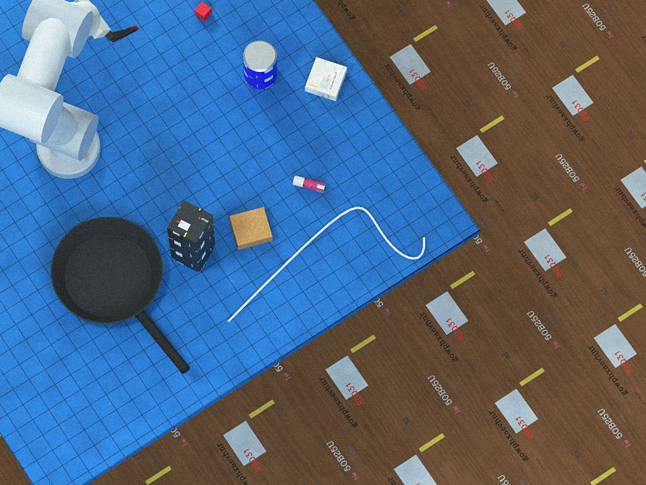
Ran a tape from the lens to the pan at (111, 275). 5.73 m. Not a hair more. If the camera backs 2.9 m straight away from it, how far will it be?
It works out to 8.63 m.
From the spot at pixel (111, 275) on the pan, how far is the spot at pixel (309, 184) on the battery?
I get 0.53 m.
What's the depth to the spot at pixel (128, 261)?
The camera is 5.74 m from the spot at pixel (128, 261).
